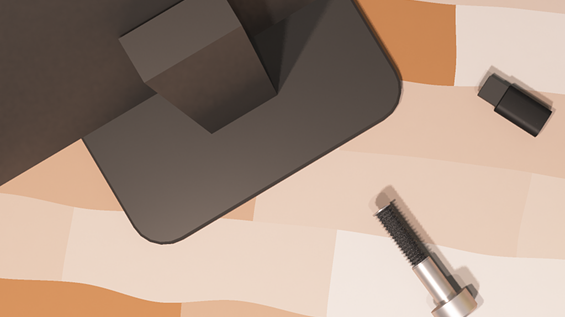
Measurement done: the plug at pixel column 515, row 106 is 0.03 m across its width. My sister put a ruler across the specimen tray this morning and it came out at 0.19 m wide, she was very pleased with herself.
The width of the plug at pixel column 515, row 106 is 0.03 m.
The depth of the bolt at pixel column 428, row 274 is 1.1 m.
